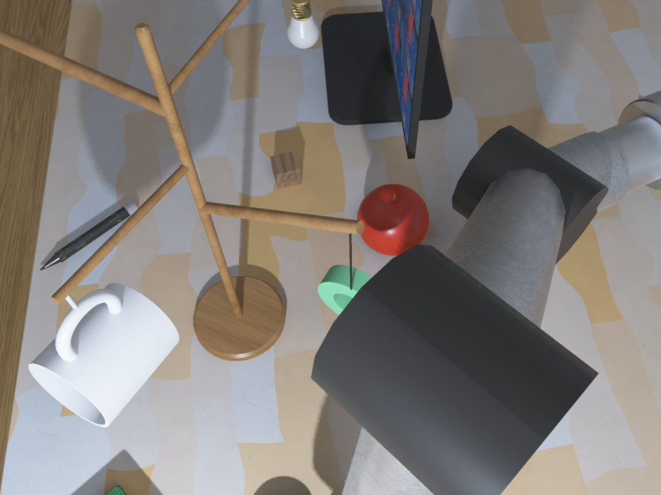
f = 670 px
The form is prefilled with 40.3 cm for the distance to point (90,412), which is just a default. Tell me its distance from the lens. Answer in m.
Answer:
0.526
